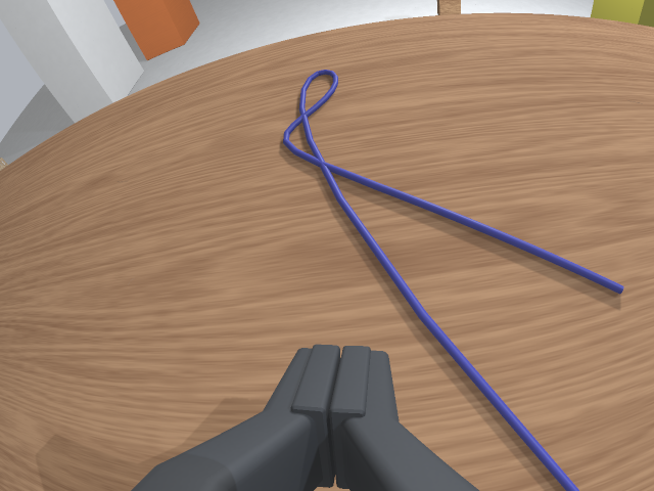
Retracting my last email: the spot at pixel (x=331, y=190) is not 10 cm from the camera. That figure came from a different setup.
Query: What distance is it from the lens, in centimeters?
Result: 16.1
